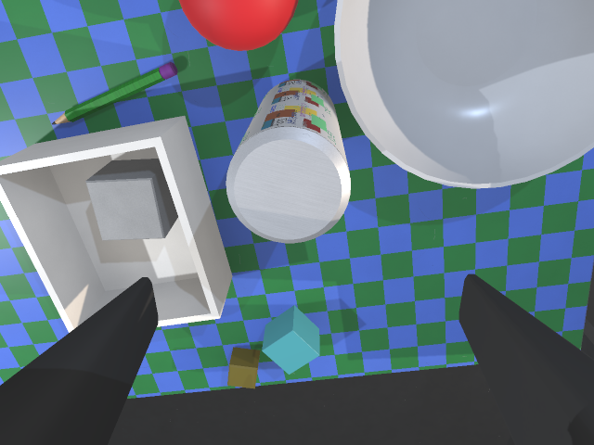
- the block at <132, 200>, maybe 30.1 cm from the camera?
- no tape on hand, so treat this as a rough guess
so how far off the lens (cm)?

28.6 cm

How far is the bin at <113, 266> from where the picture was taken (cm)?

36 cm

